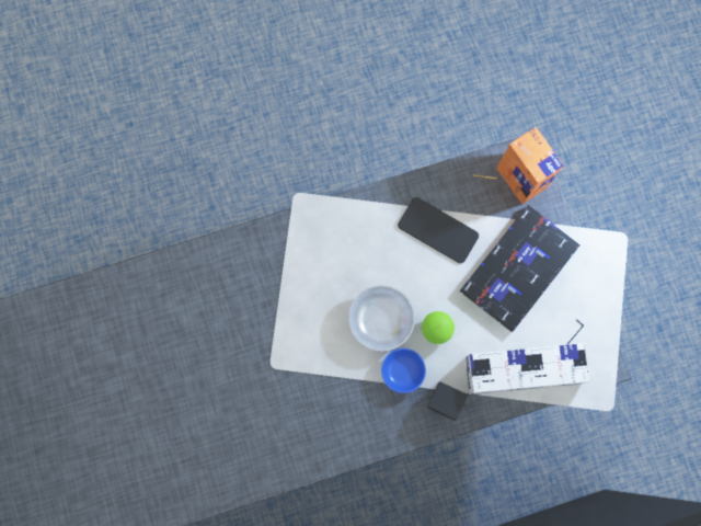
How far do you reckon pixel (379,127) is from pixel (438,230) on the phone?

roughly 75 centimeters

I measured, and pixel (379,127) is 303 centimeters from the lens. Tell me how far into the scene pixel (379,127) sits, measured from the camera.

303 centimeters

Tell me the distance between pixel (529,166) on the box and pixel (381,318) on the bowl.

roughly 45 centimeters

